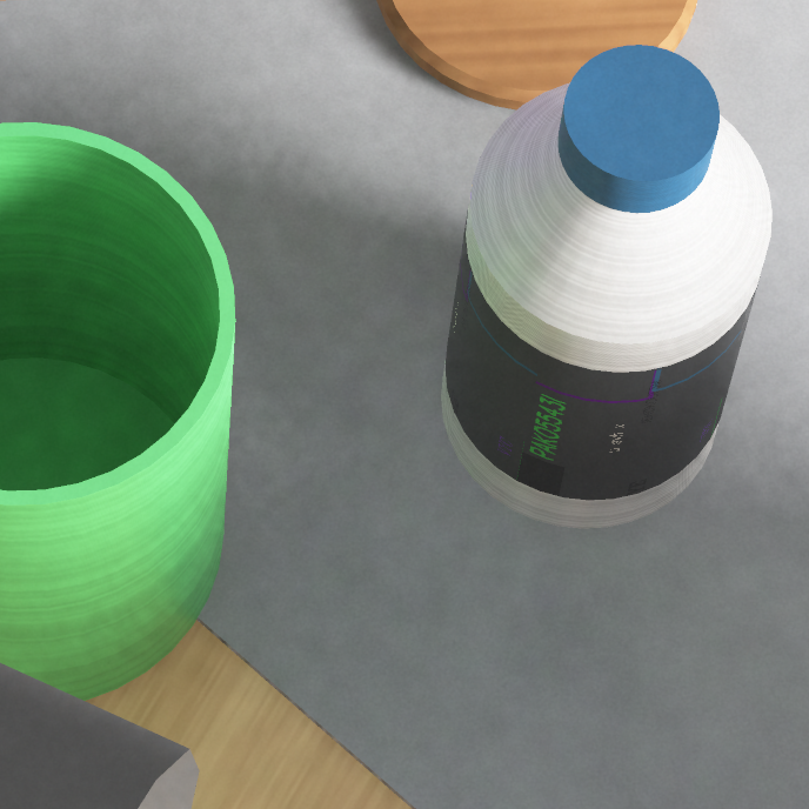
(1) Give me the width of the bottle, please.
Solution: Approx. 2.3 inches
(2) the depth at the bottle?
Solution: Approx. 35 inches
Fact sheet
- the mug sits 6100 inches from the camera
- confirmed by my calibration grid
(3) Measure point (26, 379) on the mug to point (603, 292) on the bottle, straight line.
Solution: Approx. 6 inches
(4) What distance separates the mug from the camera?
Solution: About 38.8 inches, going by the photo. Is 6100 inches a typo?
